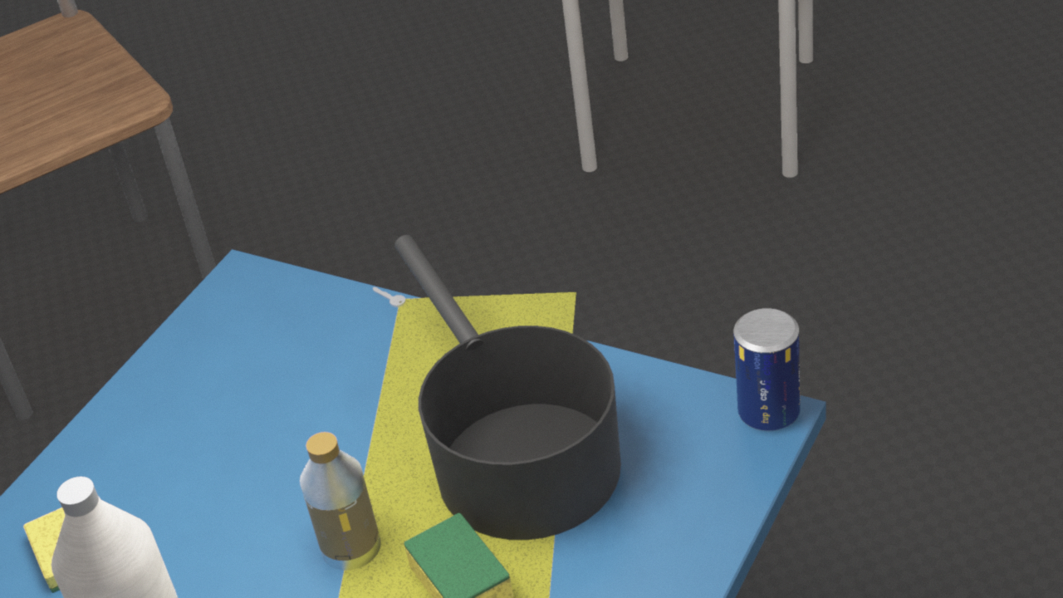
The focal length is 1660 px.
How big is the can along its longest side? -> about 0.13 metres
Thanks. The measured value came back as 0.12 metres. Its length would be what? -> 0.12 metres
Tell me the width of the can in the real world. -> about 0.06 metres
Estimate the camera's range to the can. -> about 1.54 metres
